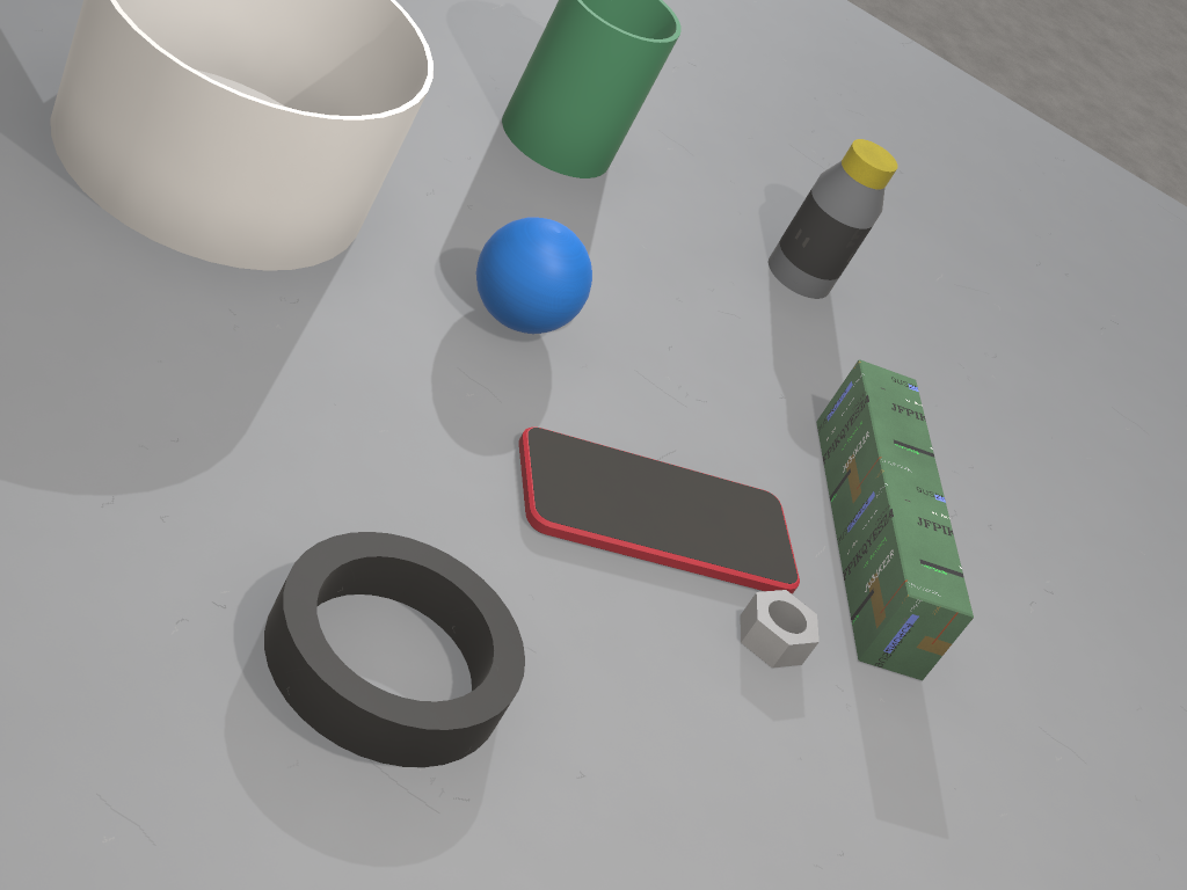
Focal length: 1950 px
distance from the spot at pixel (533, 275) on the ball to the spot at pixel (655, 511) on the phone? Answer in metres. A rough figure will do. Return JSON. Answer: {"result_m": 0.14}
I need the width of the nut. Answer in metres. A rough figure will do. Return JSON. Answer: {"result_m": 0.04}
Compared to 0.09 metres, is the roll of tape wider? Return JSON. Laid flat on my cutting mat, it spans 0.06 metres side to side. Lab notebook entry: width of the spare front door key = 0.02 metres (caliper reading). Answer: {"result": false}
